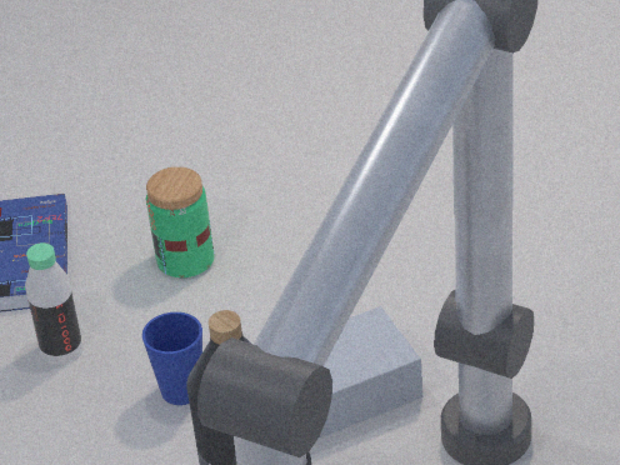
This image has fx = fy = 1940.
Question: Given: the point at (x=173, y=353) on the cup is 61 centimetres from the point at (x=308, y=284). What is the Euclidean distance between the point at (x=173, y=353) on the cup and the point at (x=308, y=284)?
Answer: The direct distance between the point at (x=173, y=353) on the cup and the point at (x=308, y=284) works out to 61 centimetres.

